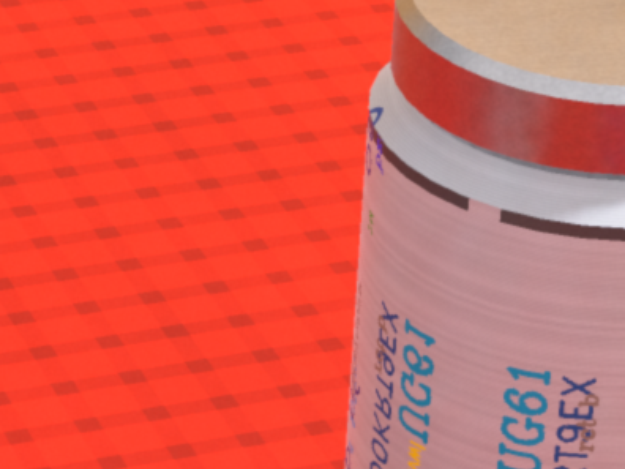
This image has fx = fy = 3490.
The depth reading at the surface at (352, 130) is 80.3 cm.
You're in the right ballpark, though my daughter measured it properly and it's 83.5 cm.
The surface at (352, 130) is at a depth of 83.5 cm.
